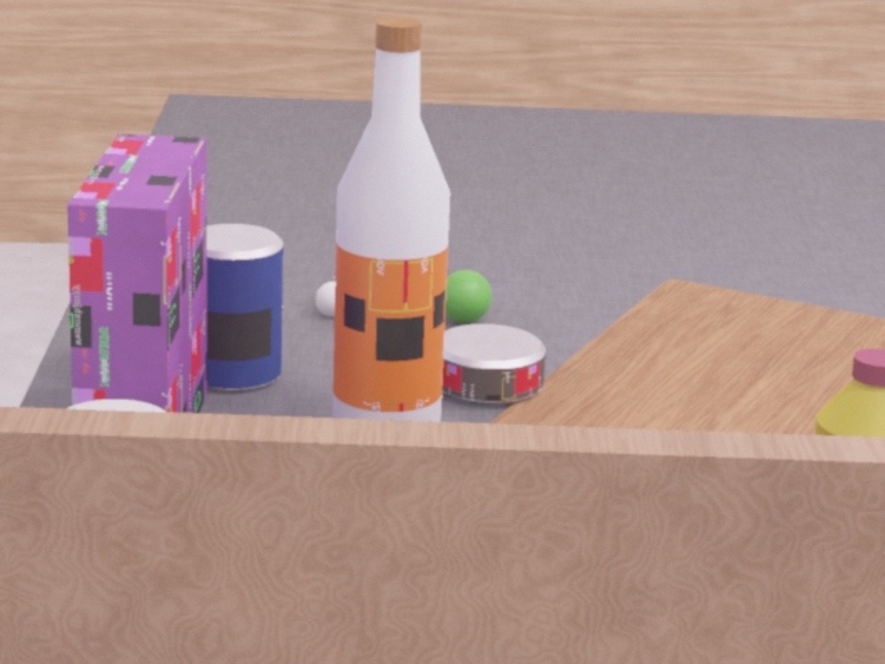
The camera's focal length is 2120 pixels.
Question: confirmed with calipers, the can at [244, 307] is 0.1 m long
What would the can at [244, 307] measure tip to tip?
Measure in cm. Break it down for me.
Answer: Physical span ≈ 10.0 cm, as given
So the length is 10.0 cm.
